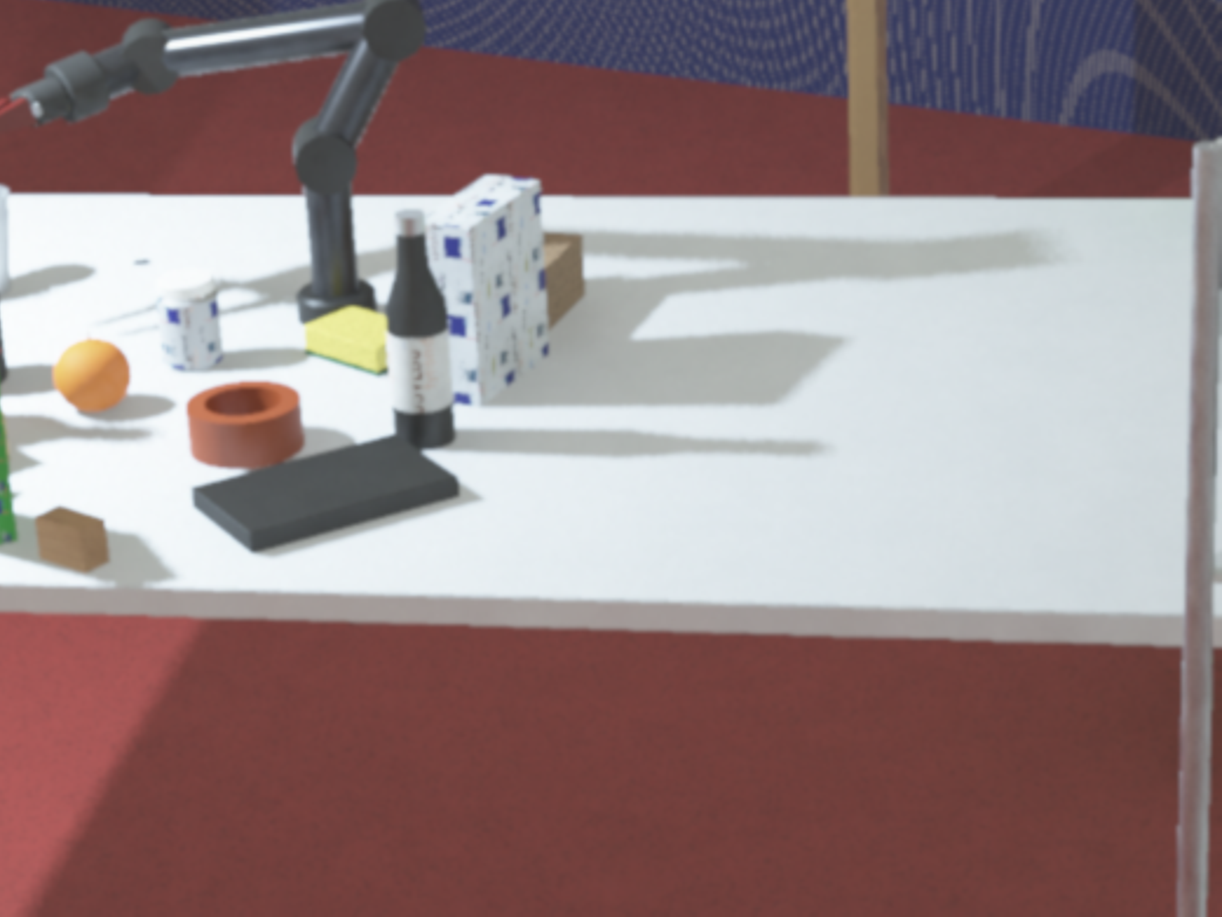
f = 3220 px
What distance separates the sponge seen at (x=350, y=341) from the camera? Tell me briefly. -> Looks like 3.3 metres.
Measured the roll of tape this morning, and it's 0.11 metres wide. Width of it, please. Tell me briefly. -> 0.11 metres
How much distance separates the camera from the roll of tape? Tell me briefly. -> Depth: 3.13 metres.
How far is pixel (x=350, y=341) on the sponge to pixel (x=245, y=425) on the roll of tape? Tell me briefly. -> Straight line: 0.27 metres.
